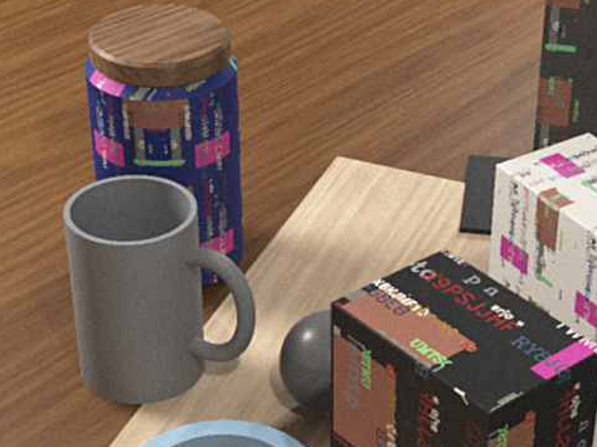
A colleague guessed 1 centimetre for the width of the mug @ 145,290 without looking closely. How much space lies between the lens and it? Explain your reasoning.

Real span ≈ 9.1 cm
Edge pixels: (73, 296), (245, 277)
Apparent span = √((245 - 73)² + (296 - 277)²) = 173 px
Focal length ≈ 1620 px
Depth = focal length · real span / apparent span = 1620 · 9.1 / 173 = 85.2 cm
